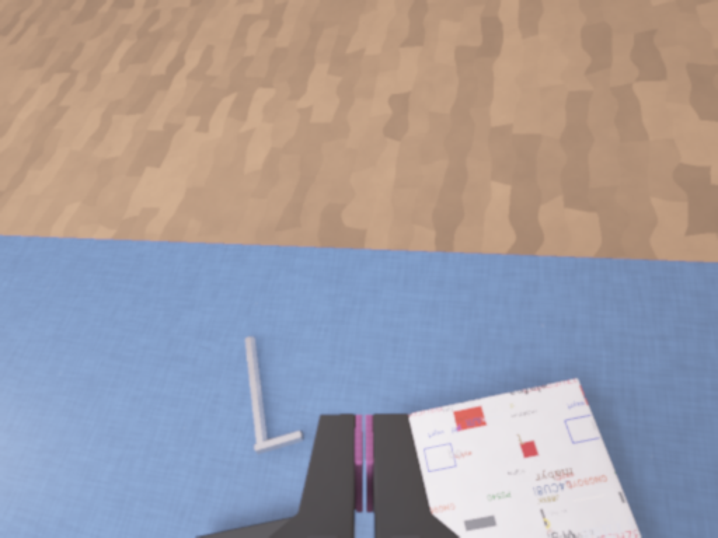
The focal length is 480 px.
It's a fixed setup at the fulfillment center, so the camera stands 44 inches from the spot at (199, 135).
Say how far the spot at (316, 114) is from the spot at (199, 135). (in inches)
Straight line: 11 inches.
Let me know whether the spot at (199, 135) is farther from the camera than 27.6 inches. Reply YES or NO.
YES.
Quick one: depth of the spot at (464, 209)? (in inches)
It's 33.6 inches away.
